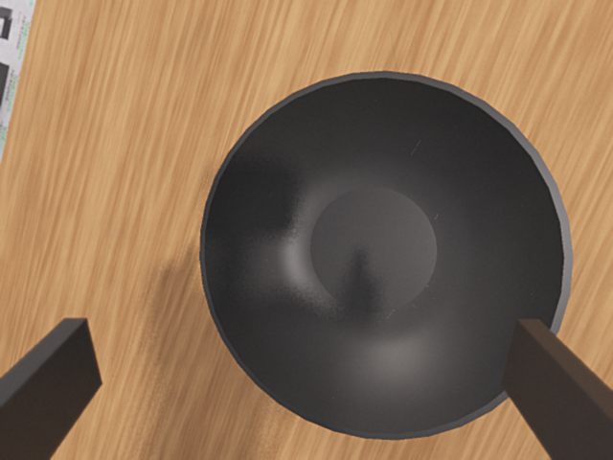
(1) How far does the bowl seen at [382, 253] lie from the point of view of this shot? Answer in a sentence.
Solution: The depth of the bowl seen at [382, 253] is 20.5 centimeters.
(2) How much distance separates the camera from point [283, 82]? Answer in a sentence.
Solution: Measured from the camera, point [283, 82] is 22.2 centimeters away.
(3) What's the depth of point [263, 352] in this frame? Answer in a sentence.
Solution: The range from the camera to point [263, 352] is 19.5 centimeters.
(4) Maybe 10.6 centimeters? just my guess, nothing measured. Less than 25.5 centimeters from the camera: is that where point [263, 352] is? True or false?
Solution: true
